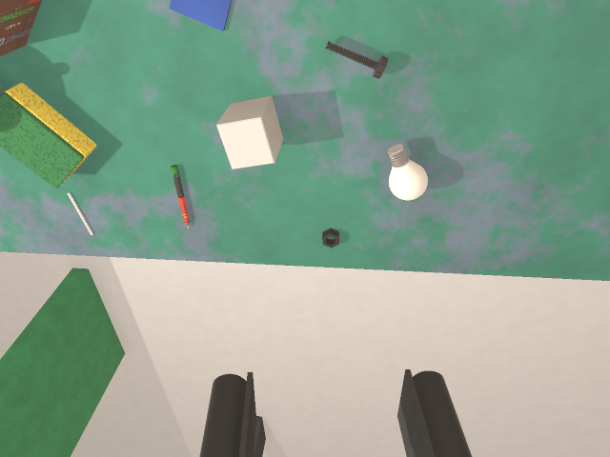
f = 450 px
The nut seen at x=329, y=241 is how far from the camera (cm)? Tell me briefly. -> 53.6 centimetres.
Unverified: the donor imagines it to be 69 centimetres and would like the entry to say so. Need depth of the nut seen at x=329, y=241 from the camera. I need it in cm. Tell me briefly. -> Roughly 53.6 centimetres from the viewpoint.
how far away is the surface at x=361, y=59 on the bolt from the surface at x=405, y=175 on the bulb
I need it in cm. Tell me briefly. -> That's roughly 11.6 centimetres.
